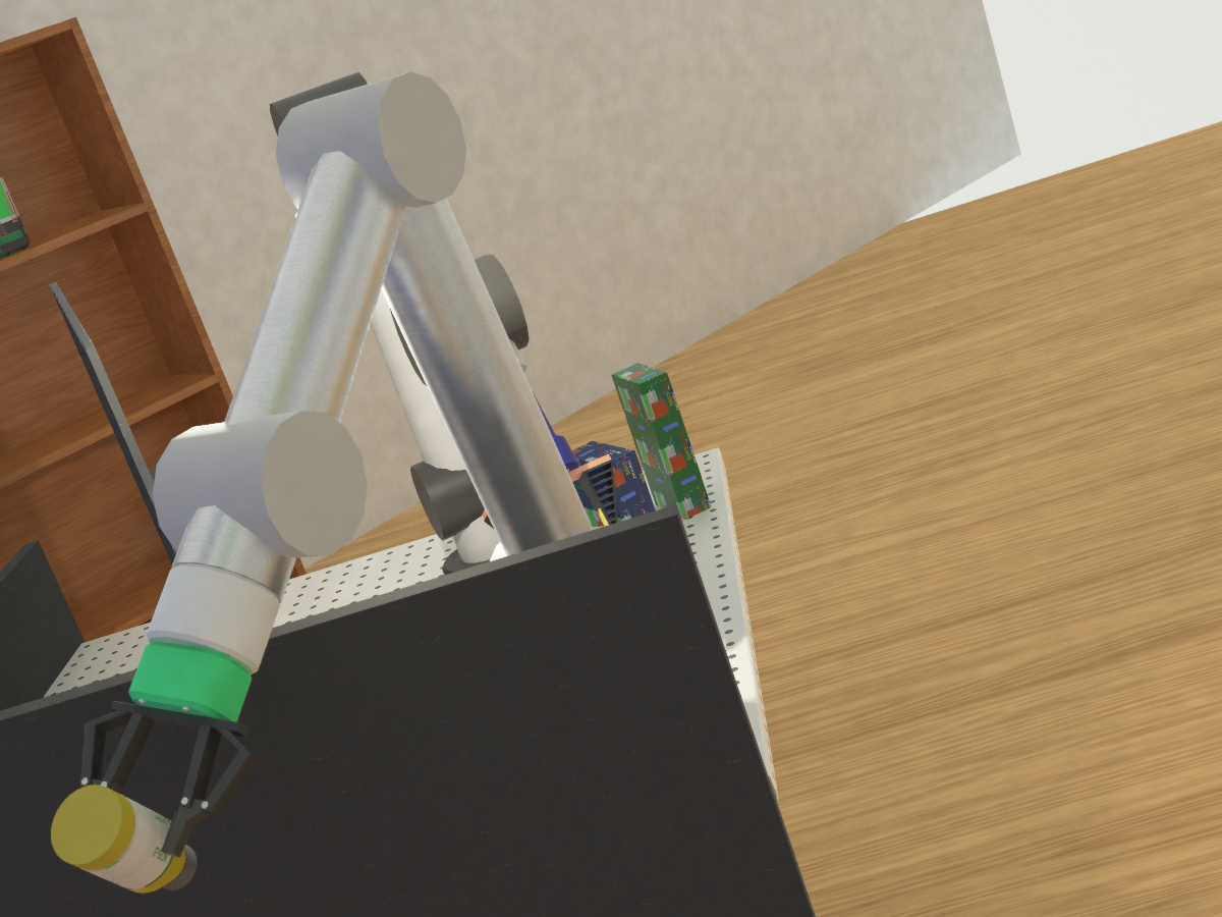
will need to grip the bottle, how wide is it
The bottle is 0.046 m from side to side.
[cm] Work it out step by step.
True span ~ 4.6 cm (your figure)
There's nothing to calculate: the width is 4.6 cm.
